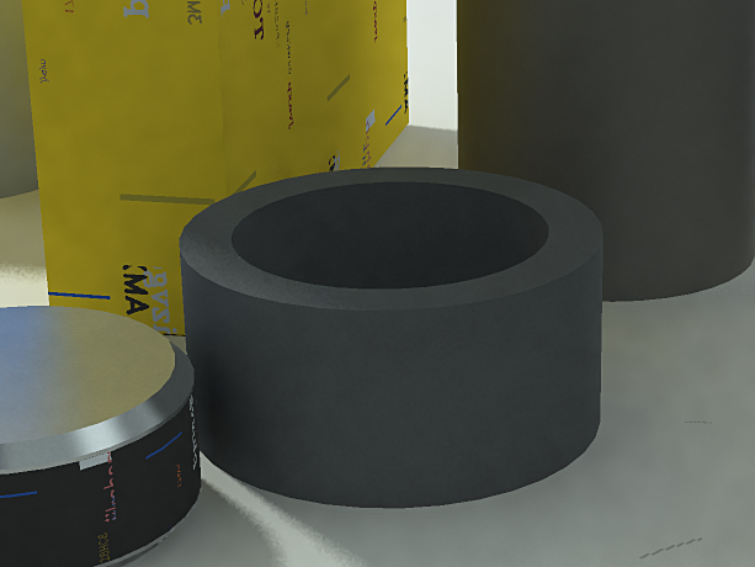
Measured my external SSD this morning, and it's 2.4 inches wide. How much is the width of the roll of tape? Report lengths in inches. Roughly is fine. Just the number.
4
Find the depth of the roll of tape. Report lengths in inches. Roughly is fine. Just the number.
17
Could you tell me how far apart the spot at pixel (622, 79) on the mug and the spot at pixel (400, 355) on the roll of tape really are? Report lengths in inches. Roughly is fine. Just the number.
5
